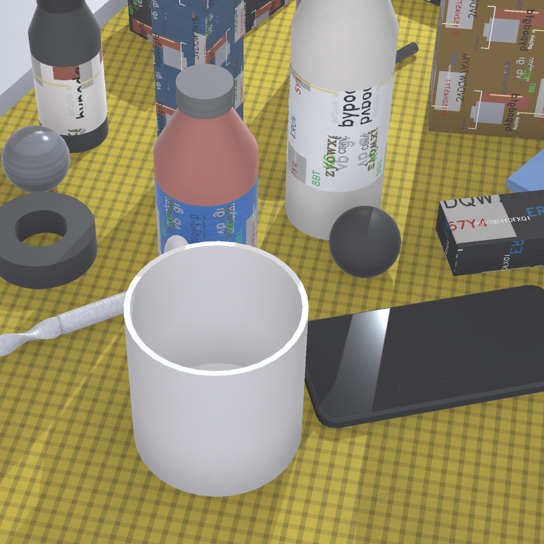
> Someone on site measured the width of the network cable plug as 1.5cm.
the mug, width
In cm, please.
8.8 cm
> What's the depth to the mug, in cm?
74.6 cm
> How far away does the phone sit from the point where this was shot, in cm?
76.5 cm
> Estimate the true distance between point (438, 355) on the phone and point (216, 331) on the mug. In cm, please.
12.6 cm
